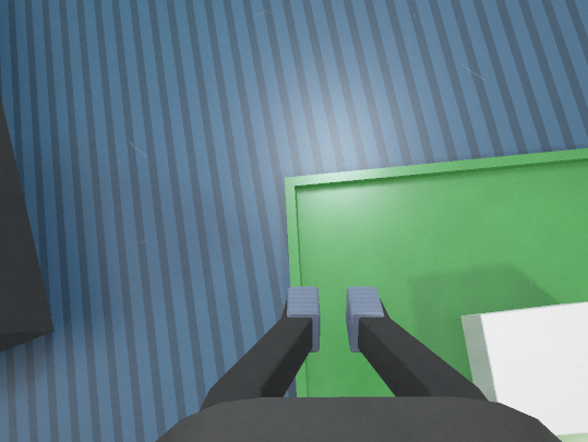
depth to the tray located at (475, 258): 29.4 centimetres
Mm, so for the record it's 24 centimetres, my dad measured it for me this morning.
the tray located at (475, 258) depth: 24 centimetres
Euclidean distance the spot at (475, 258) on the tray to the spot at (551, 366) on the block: 6.5 centimetres
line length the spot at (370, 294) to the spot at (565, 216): 15.5 centimetres
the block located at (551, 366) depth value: 18.6 centimetres
